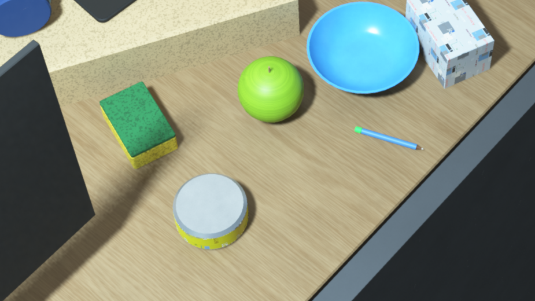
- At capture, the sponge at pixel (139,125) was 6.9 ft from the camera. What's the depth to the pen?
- 7 ft
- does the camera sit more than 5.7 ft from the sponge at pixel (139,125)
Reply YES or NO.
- YES
